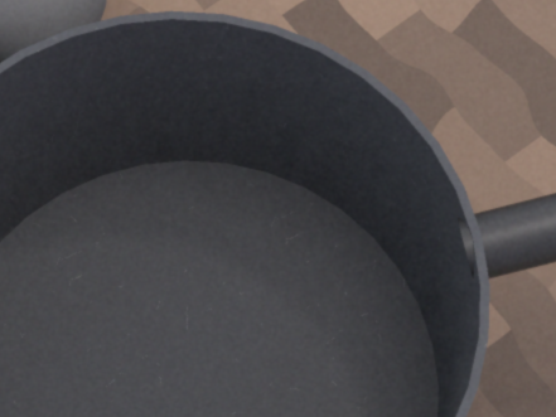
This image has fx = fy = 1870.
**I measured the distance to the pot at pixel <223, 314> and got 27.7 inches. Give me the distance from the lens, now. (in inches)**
27.7 inches

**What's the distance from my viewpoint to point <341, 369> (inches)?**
27.4 inches

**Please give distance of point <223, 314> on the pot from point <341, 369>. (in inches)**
1.9 inches

